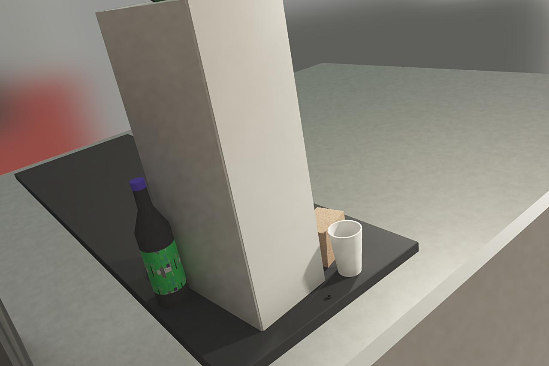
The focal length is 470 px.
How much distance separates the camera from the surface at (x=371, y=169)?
About 3380 mm from the camera.
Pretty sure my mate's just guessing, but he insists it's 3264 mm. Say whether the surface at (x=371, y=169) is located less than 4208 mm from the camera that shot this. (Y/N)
Y
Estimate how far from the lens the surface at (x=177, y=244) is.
Depth: 1055 mm.
